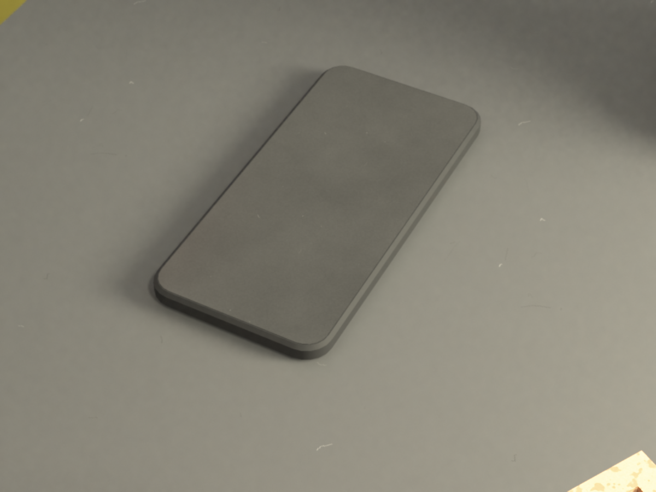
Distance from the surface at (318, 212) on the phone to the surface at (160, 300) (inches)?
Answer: about 3 in
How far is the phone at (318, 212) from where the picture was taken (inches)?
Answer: about 23.6 in
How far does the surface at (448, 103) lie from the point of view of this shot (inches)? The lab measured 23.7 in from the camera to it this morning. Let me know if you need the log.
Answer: 23.7 in
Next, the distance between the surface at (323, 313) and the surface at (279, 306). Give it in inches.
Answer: about 0.6 in
